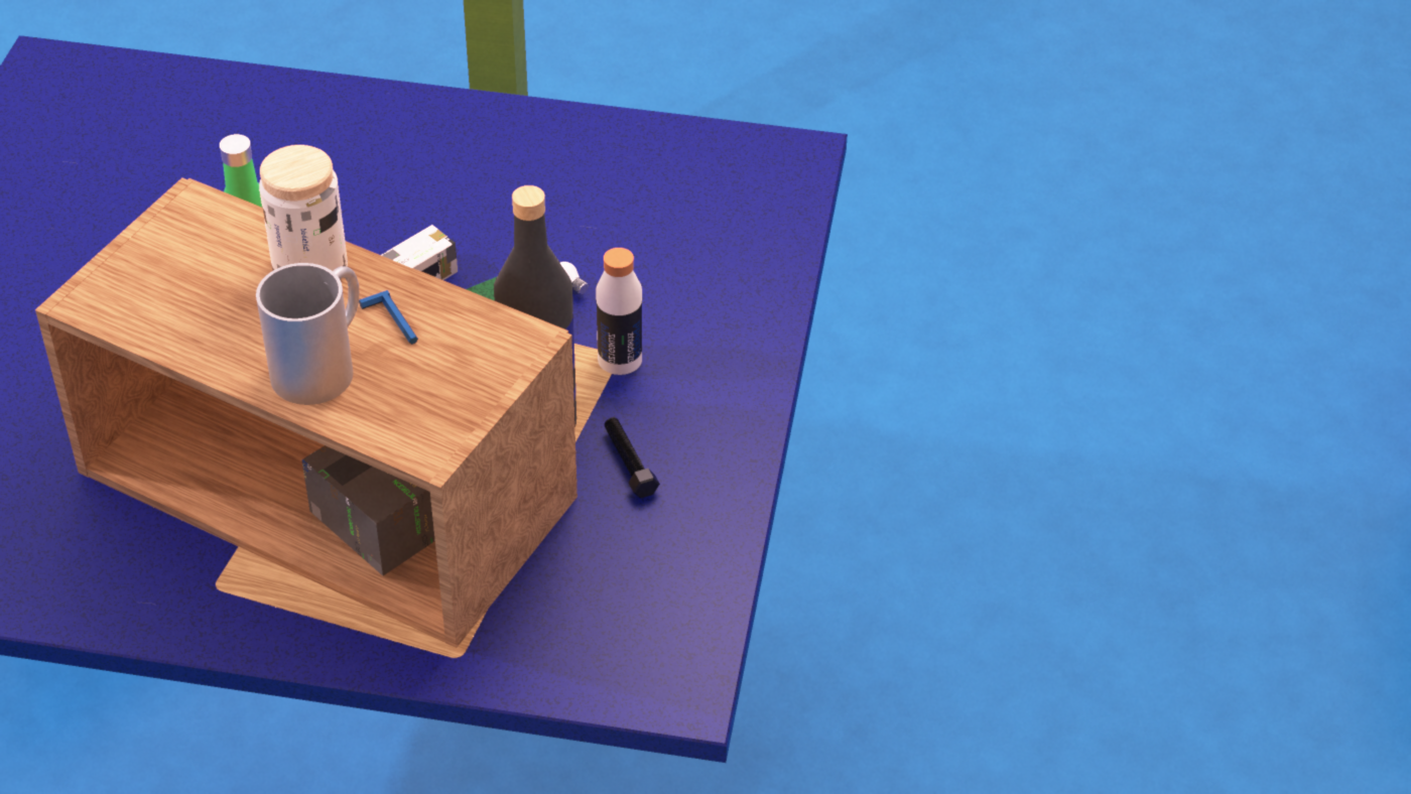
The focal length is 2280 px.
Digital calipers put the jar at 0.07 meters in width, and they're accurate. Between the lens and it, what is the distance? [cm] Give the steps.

True size = 7.0 cm (from the question)
Opposite edges: (263, 214), (339, 204)
Apparent size = sqrt((339 - 263)^2 + (214 - 204)^2) = 77 px
Depth = focal length * true size / apparent size = 2280 * 7.0 / 77 = 207.3 cm
